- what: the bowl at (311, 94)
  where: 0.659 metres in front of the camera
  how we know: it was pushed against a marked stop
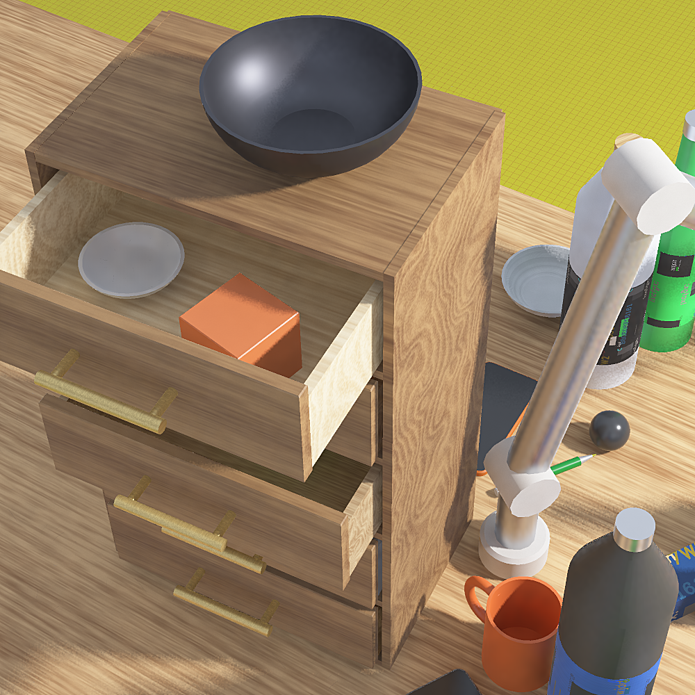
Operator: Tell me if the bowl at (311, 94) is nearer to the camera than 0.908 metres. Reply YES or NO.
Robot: YES
